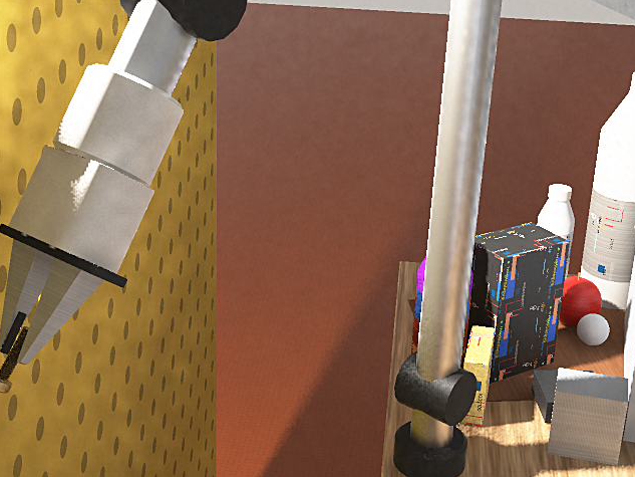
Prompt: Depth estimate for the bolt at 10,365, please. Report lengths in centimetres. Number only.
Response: 70.7

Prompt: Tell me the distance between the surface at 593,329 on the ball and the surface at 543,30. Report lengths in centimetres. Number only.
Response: 438.8

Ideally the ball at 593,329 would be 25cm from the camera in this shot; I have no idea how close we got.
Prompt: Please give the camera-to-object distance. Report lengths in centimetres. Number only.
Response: 141.8

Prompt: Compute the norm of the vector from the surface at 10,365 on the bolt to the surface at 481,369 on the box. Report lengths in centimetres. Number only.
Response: 64.5

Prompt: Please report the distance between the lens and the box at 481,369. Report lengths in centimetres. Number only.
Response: 123.5

